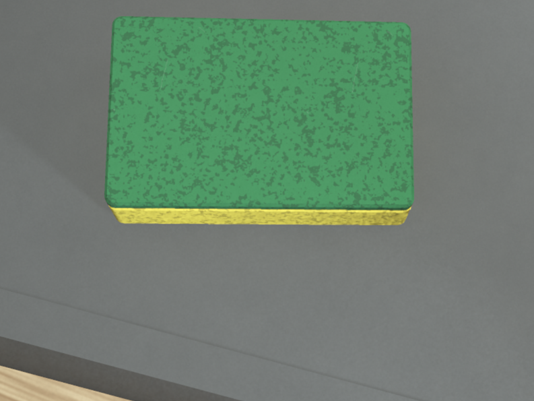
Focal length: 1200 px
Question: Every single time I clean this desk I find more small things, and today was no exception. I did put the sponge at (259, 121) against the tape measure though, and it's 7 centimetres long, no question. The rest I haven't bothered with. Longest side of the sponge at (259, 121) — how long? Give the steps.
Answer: True size = 7.0 cm (your figure)
So the length is 7.0 cm.
